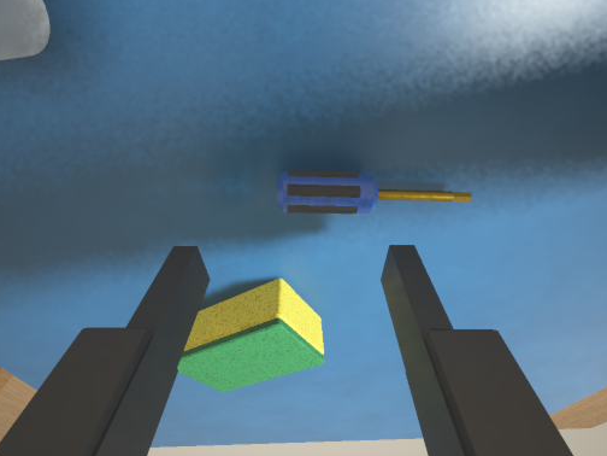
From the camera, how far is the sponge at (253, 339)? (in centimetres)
About 16.8cm.

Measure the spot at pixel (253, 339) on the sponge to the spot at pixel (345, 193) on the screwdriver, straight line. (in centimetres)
About 11.3cm.

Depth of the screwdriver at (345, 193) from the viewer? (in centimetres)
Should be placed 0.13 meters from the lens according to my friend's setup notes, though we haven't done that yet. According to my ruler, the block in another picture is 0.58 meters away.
Somewhere near 12.2cm.

